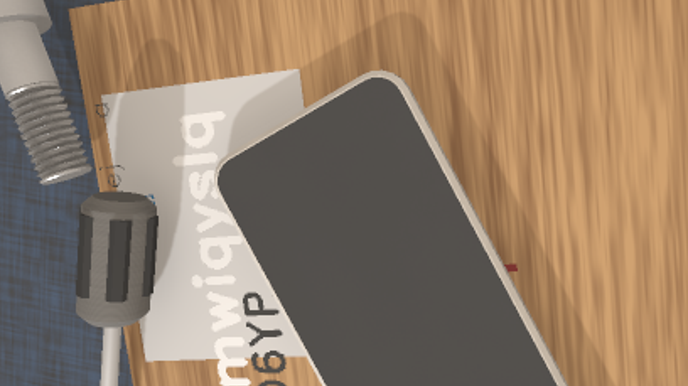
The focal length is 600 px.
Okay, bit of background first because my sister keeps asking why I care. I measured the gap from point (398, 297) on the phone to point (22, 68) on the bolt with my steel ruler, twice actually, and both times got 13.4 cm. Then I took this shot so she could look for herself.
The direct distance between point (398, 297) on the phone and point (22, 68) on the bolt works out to 13.4 cm.
